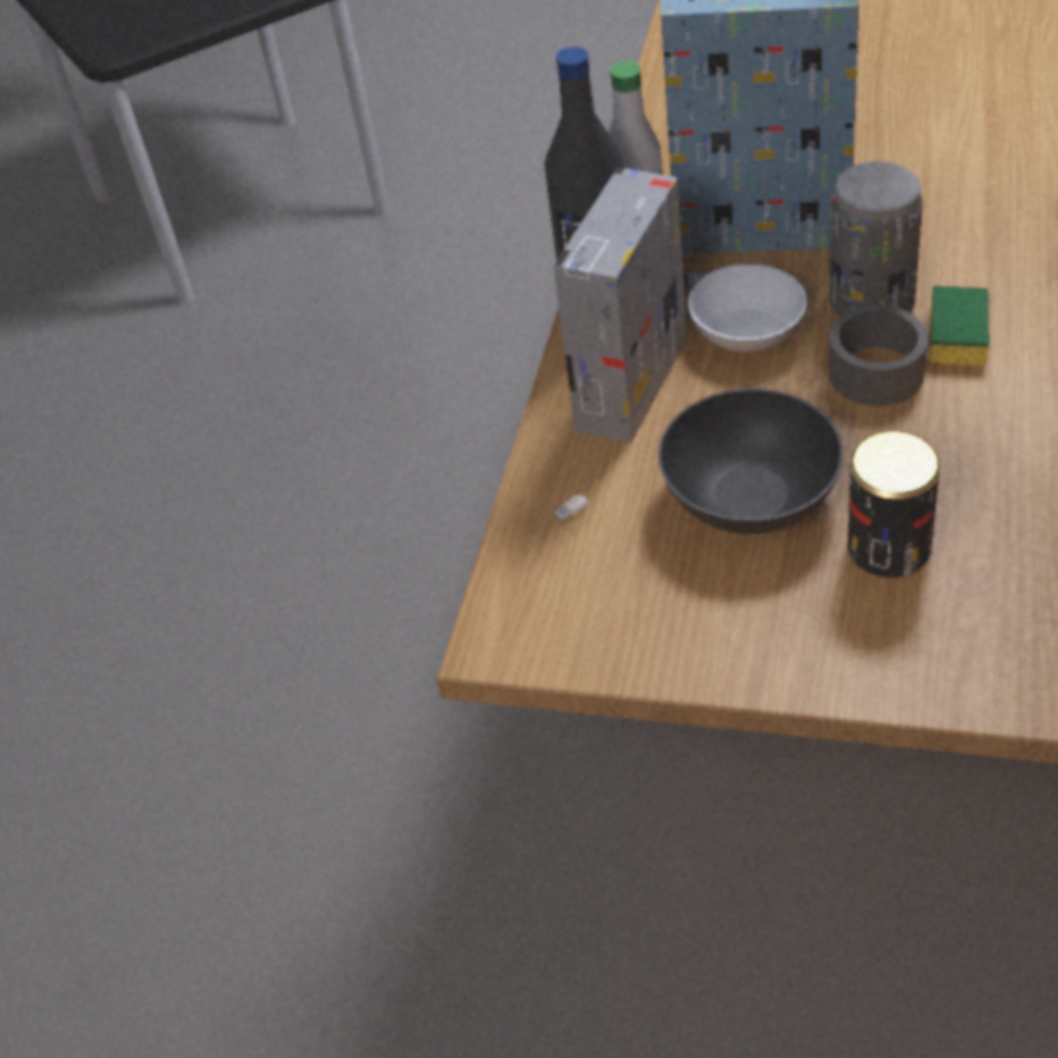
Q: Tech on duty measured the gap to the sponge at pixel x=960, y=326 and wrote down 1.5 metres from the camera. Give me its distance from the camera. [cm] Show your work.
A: Distance from the camera = 150.0 cm, as given
No estimate is needed, so the answer is 150.0 cm.
